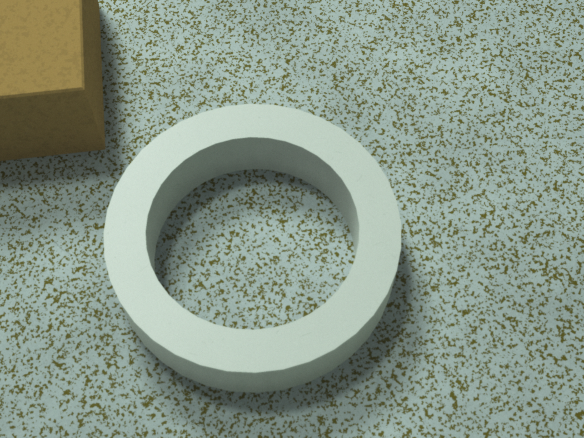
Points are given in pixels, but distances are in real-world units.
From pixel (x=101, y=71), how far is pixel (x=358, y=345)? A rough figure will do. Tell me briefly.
That's roughly 0.16 meters.
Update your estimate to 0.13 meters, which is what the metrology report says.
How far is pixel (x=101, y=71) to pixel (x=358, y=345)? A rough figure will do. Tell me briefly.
It comes to 0.13 meters.
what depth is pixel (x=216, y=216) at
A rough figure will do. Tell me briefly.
Depth: 0.29 meters.
